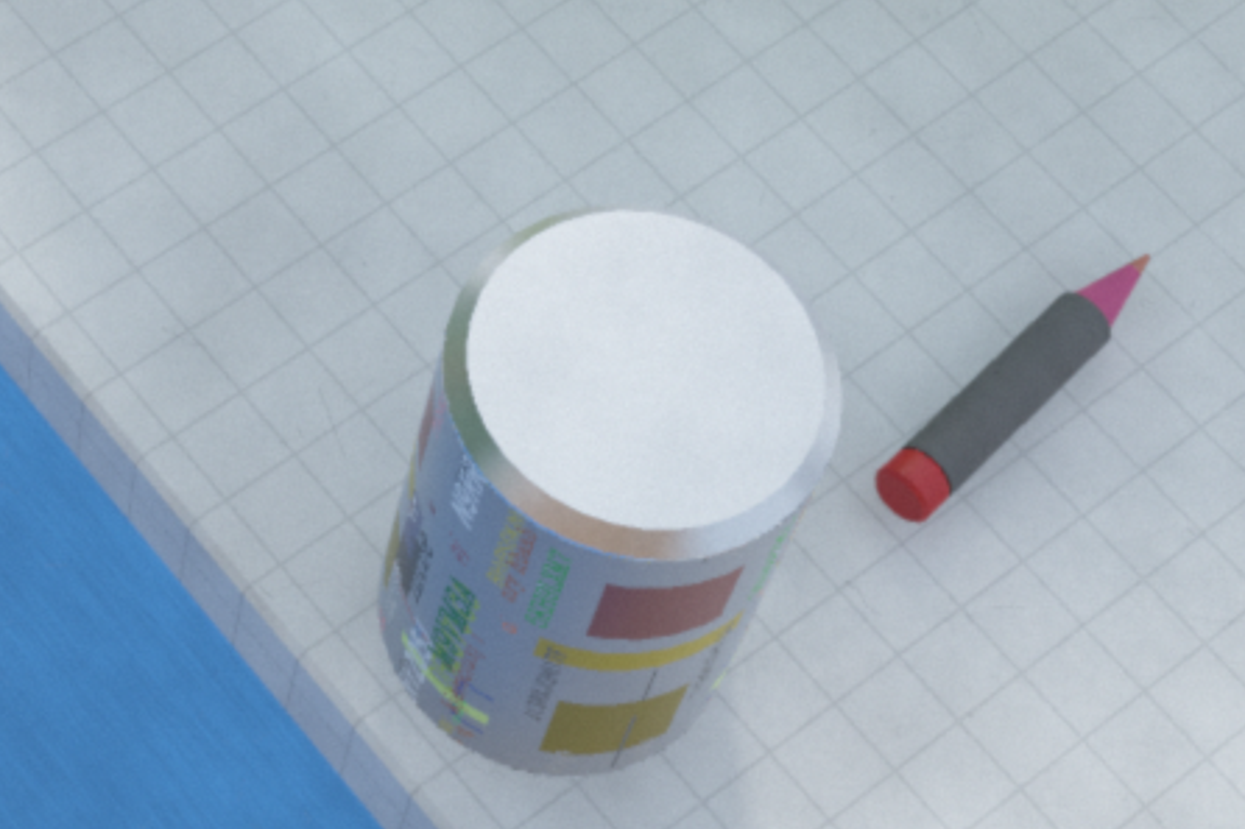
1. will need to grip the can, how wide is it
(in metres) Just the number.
0.071
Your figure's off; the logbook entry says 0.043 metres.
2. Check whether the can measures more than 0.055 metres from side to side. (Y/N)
N
